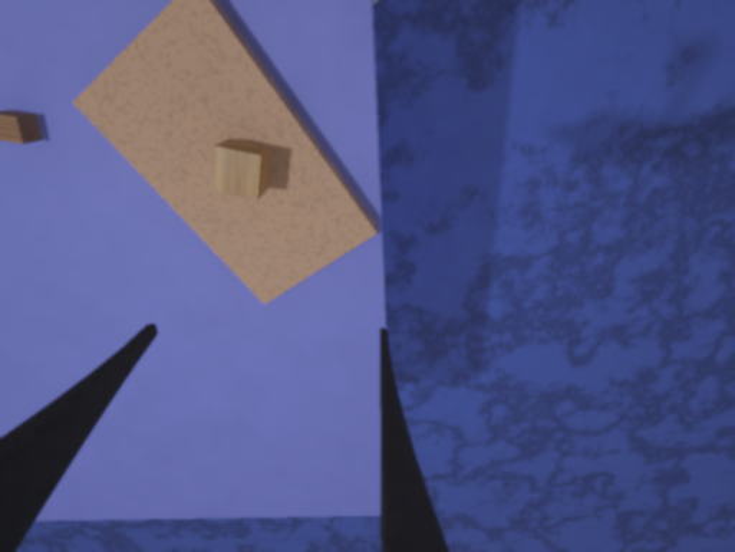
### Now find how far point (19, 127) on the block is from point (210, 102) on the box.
About 0.181m.

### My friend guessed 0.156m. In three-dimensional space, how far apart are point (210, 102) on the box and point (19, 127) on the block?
About 0.181m.

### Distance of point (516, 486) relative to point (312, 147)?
About 1.743m.

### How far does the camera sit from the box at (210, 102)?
About 0.34m.

